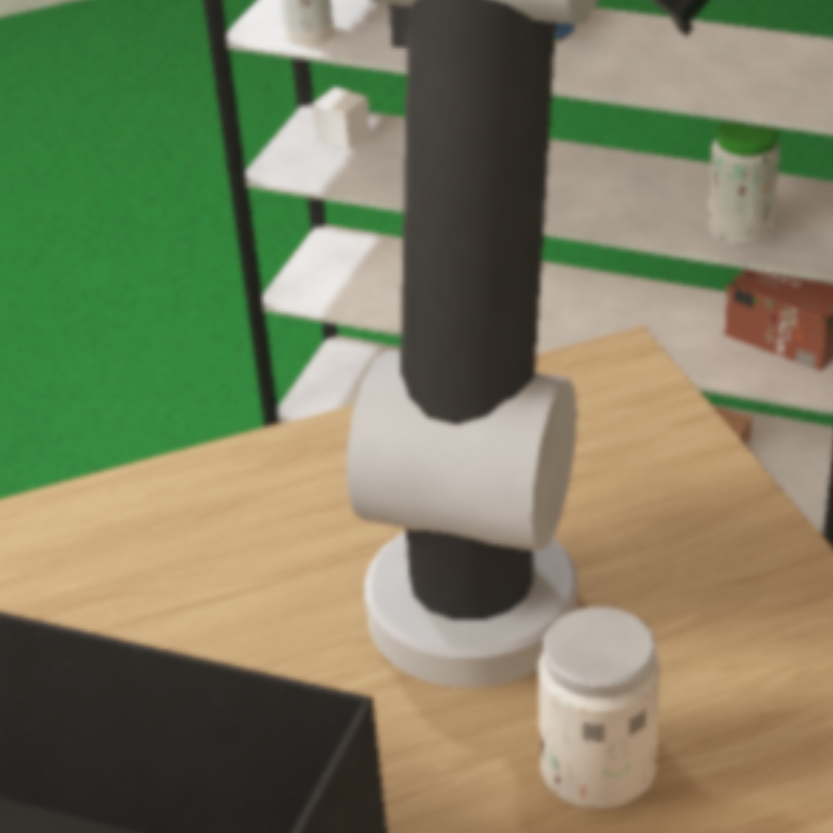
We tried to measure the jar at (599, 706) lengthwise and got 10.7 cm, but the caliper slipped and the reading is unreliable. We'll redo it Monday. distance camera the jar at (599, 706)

110 cm

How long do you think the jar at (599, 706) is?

12.3 cm

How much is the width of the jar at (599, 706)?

6.7 cm

